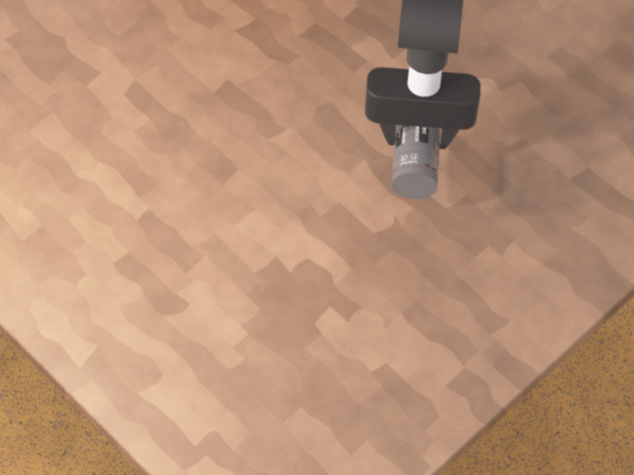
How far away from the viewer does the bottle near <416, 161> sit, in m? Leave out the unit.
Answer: 2.49
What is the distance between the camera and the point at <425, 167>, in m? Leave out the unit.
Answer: 2.49
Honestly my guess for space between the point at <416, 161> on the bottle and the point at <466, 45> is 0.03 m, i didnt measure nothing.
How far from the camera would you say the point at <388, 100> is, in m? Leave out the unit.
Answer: 2.42
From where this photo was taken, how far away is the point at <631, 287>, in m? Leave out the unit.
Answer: 2.56
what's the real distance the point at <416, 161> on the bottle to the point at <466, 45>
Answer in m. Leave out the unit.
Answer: 0.36
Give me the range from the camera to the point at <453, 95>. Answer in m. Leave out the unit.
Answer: 2.42
